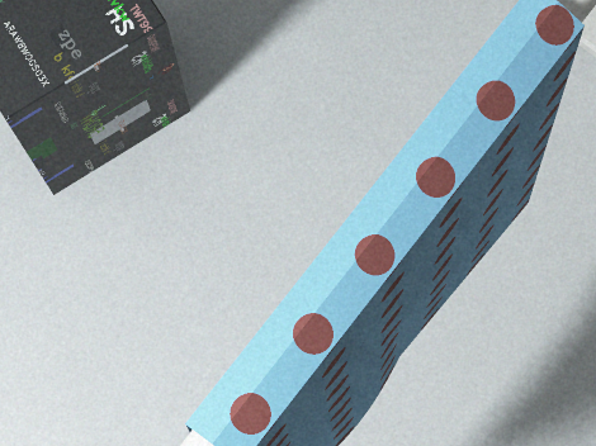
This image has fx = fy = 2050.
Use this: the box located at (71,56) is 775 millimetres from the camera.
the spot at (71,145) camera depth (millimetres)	851
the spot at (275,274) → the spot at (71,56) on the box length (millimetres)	168
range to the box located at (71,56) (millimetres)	775
